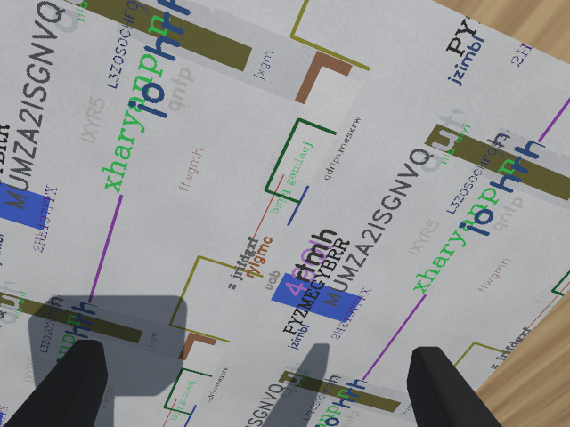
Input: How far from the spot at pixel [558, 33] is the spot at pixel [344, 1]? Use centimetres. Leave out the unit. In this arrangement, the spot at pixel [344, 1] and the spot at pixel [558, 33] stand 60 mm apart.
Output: 6
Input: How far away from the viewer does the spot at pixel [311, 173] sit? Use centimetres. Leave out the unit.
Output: 15.8
